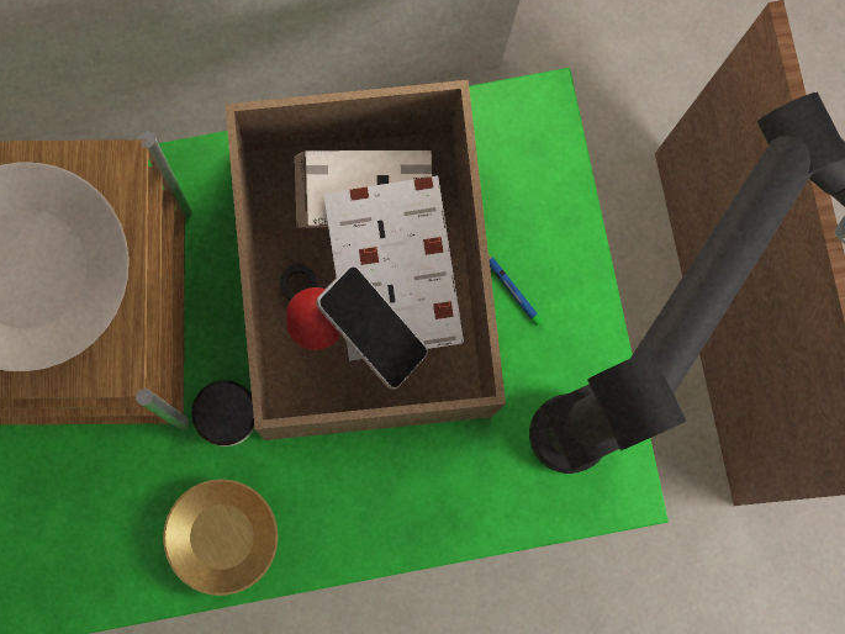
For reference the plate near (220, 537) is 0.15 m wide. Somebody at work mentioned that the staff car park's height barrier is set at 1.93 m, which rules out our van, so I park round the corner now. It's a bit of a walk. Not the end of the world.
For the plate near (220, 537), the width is 0.15 m.
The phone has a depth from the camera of 2.11 m.
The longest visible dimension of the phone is 0.15 m.
